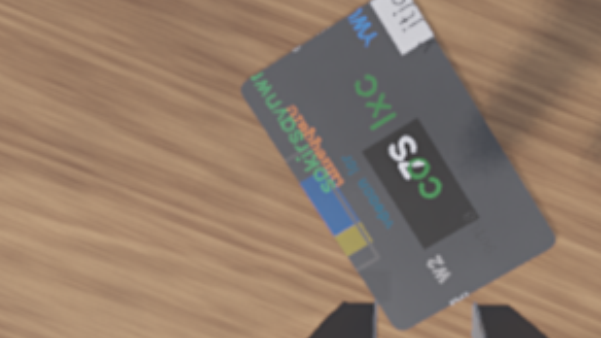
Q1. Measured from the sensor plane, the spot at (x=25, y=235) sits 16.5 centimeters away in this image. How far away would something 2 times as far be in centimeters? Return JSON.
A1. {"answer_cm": 33}

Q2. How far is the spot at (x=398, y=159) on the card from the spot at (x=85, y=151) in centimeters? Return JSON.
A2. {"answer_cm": 6.8}

